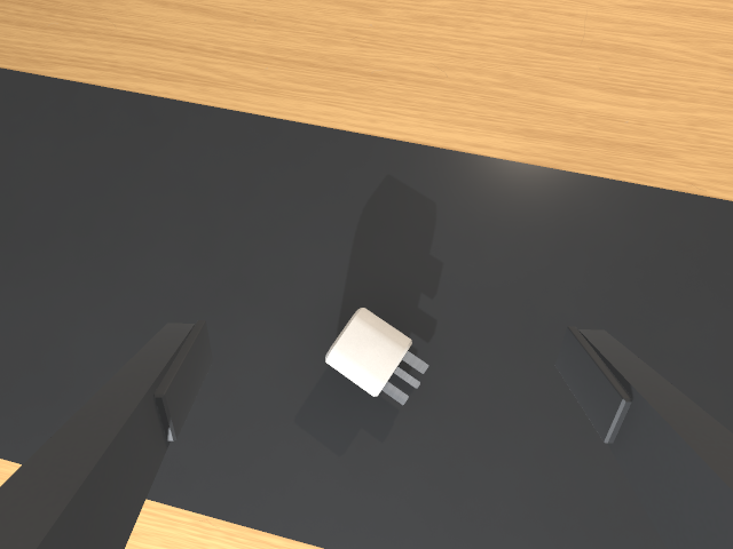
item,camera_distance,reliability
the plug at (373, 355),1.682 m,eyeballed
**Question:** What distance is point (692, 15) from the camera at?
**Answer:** 0.32 m

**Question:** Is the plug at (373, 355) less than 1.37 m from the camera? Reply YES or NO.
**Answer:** YES

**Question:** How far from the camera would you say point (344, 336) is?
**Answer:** 0.23 m

